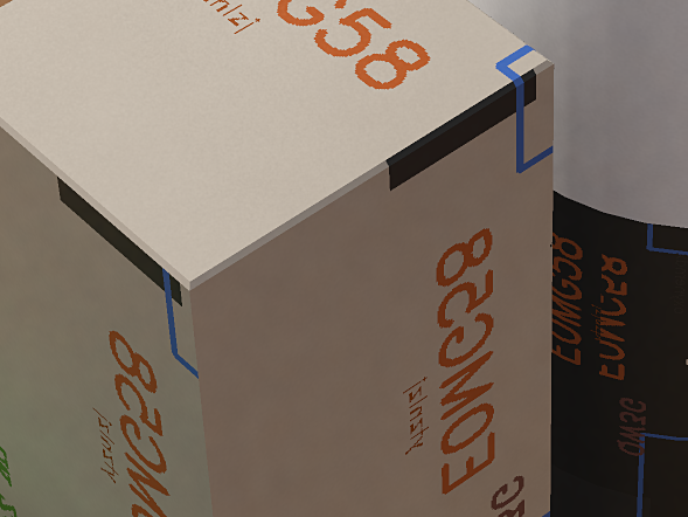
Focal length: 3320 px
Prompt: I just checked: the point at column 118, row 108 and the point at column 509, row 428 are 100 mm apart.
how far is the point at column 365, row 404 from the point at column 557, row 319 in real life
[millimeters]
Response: 80 mm

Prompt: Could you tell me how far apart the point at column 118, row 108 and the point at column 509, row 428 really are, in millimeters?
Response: It comes to 100 mm.

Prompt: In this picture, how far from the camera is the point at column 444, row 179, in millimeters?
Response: That's 516 mm.

